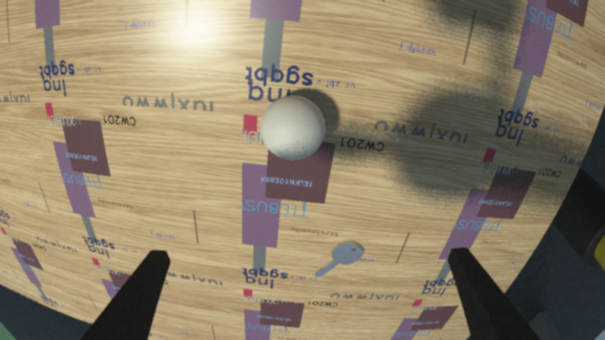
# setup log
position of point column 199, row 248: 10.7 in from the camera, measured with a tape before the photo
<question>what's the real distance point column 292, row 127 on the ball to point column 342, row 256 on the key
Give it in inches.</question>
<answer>The segment joining point column 292, row 127 on the ball and point column 342, row 256 on the key has a length of 5.7 in.</answer>
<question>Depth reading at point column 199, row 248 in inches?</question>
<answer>The distance between the lens and point column 199, row 248 is 10.7 in.</answer>
